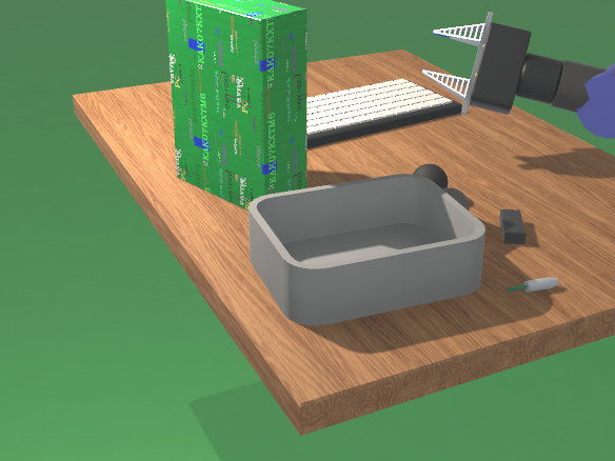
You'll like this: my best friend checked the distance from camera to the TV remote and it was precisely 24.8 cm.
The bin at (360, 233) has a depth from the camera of 91.2 cm.
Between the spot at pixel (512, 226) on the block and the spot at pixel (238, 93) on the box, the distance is 30.2 cm.
